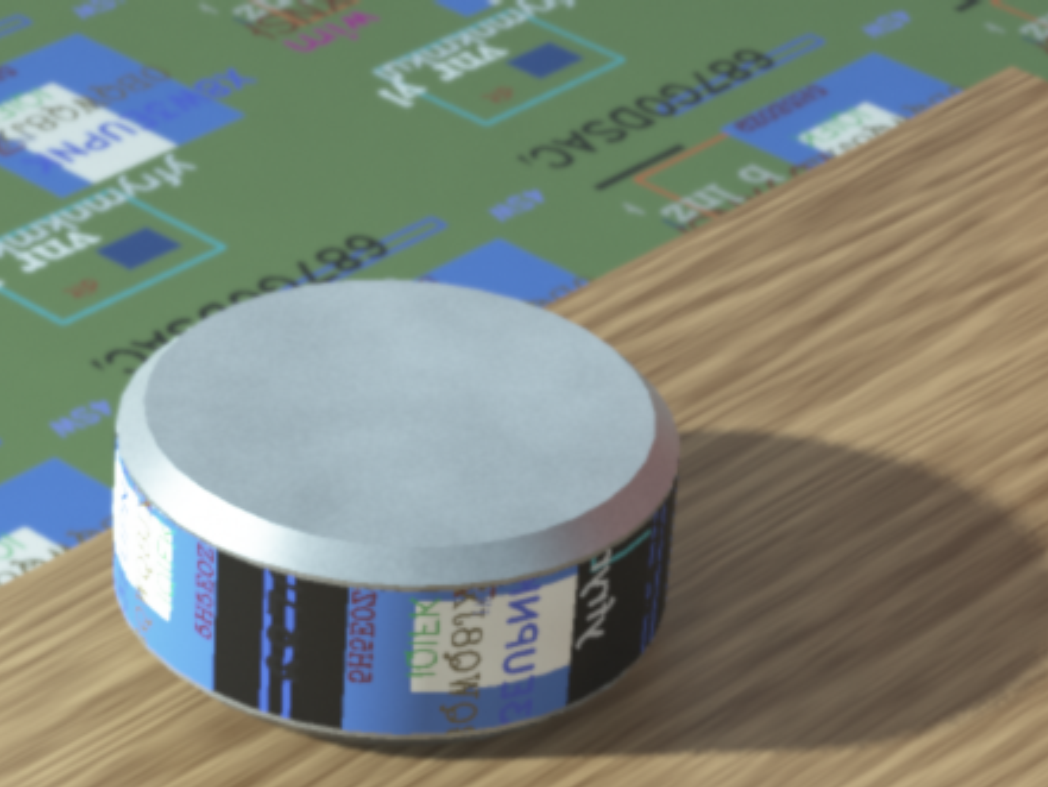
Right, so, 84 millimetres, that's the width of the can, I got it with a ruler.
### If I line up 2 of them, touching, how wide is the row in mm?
168 millimetres

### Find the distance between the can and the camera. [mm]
approx. 652 millimetres

